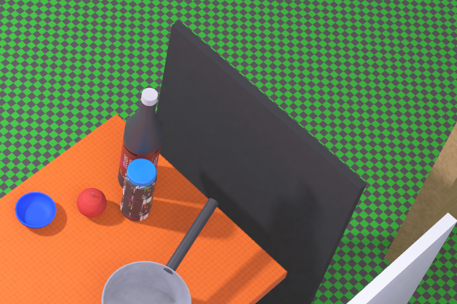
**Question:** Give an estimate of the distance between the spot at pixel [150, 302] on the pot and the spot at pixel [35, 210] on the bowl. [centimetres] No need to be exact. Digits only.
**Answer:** 31

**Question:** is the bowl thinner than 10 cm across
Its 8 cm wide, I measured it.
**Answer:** yes

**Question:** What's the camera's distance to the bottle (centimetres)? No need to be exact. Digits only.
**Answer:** 251

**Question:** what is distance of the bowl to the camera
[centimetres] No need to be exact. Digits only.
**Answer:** 264

